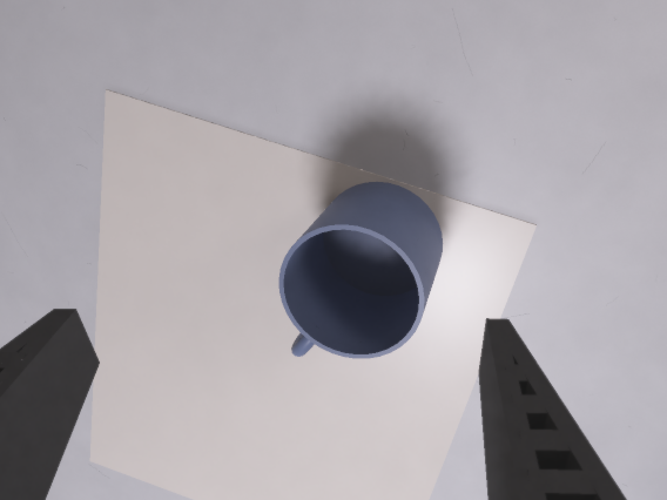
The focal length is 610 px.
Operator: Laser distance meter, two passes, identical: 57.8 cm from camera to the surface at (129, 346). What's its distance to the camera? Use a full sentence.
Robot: Relative to the camera, the surface at (129, 346) sits at a depth of 57.8 cm.
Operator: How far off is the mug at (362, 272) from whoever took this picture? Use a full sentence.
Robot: The camera is separated from the mug at (362, 272) by 47.1 cm.
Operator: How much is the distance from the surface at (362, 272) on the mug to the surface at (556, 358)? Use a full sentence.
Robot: A straight line from the surface at (362, 272) on the mug to the surface at (556, 358) would be 16.5 cm long.
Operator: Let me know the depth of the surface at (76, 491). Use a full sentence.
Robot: Seen from the camera, the surface at (76, 491) lies at a depth of 68.8 cm.
